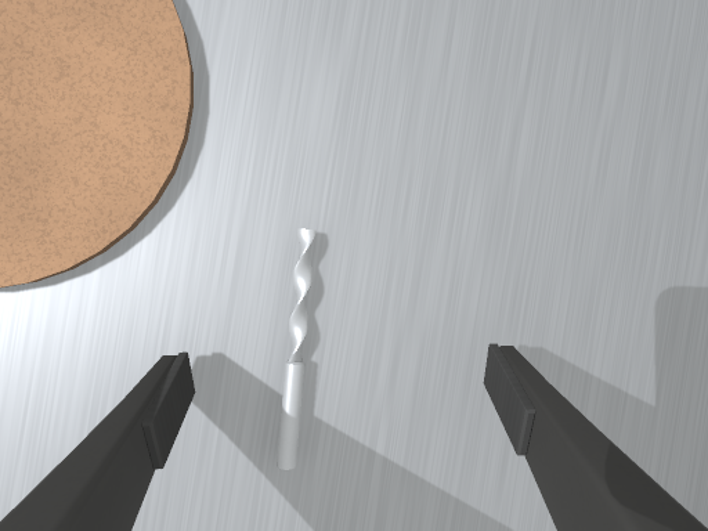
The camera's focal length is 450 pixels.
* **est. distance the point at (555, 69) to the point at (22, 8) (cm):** 13.8
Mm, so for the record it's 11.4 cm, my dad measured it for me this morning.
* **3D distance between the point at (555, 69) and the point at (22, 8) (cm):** 11.4
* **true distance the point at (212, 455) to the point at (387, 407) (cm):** 4
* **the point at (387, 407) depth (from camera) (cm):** 10.3
